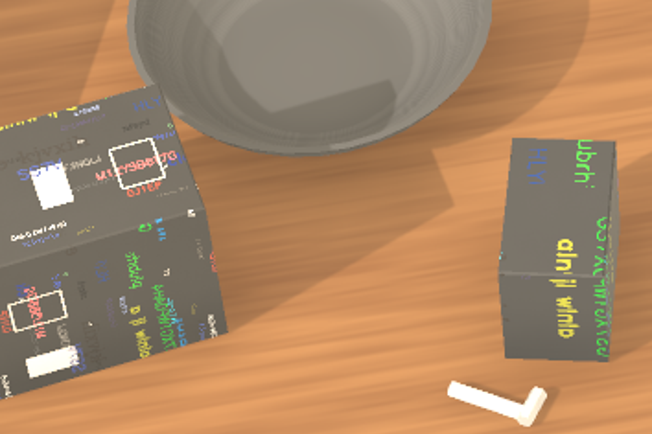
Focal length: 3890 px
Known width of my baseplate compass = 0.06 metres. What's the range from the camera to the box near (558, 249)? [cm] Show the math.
True size ≈ 4.2 cm
Edge pixels: (502, 244), (616, 254)
Size in the image = √((616 − 502)² + (254 − 244)²) = 114 px
Depth = focal length × true size / size in the image = 3890 × 4.2 / 114 = 143.3 cm
